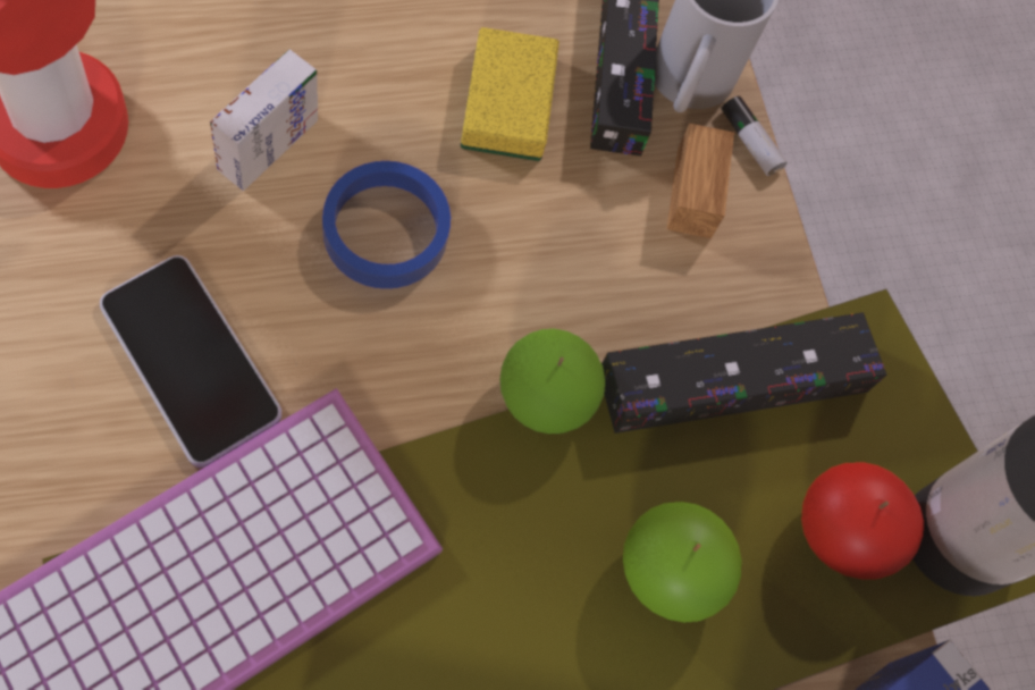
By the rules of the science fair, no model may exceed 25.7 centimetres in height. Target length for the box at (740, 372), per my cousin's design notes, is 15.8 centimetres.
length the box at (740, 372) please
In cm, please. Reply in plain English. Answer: The longest visible dimension of the box at (740, 372) is 18.9 centimetres.
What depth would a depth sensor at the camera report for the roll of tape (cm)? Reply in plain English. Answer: Relative to the camera, the roll of tape sits at a depth of 98.4 centimetres.
